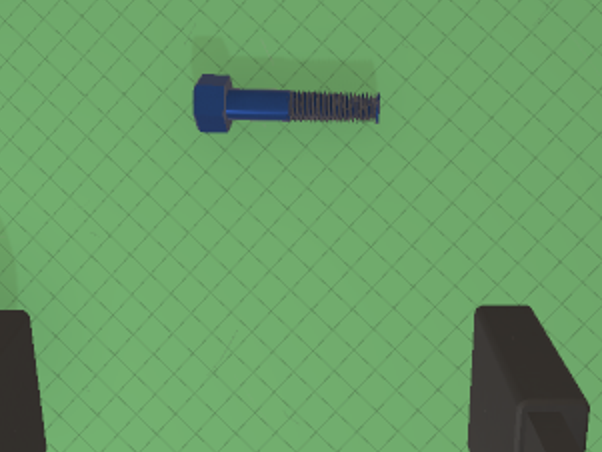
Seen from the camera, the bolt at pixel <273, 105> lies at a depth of 12 inches.
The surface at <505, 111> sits 12 inches from the camera.
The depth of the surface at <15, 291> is 13 inches.
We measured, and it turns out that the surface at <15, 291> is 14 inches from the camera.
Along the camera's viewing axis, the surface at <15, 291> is 14 inches out.
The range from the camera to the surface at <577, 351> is 13 inches.
